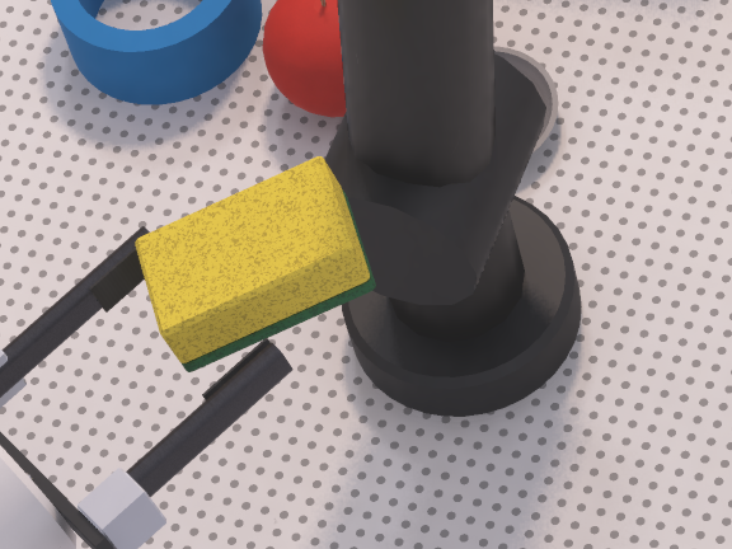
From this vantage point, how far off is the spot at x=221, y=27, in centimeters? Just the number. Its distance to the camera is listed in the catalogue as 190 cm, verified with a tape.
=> 190
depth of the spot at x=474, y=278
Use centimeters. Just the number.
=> 171
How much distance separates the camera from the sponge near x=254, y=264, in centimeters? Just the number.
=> 157
